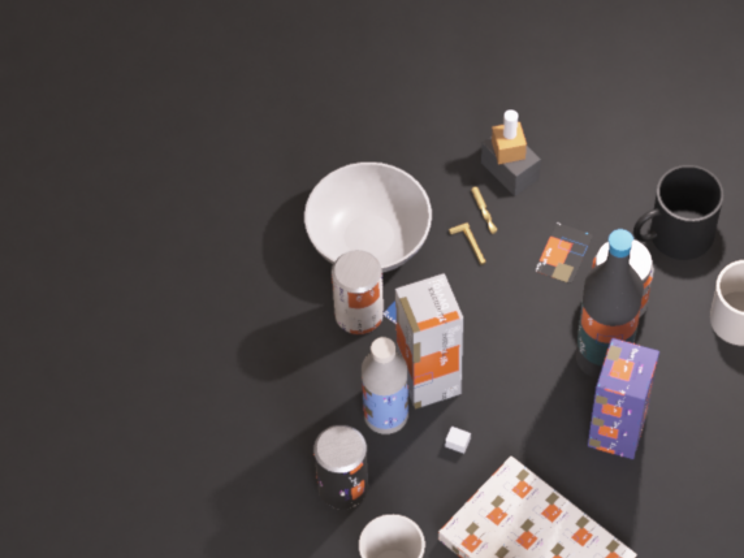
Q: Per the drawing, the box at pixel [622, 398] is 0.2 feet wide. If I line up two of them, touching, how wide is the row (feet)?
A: 0.4
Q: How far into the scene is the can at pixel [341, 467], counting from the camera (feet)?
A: 7.7
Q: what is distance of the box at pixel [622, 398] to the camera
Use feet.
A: 7.7
